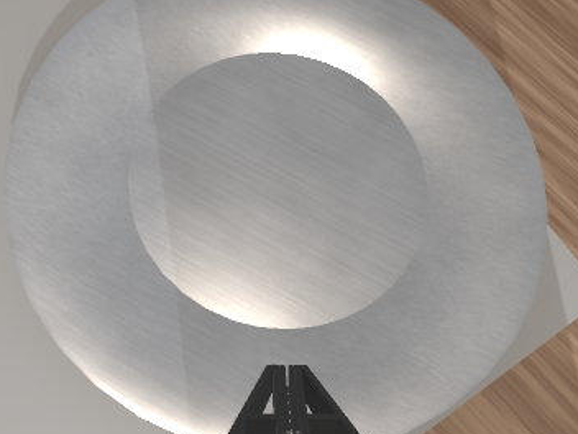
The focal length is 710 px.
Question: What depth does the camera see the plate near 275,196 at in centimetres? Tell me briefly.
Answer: Relative to the camera, the plate near 275,196 sits at a depth of 32.2 centimeters.

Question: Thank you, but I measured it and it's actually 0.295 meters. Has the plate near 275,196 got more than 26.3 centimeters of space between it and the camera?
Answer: yep

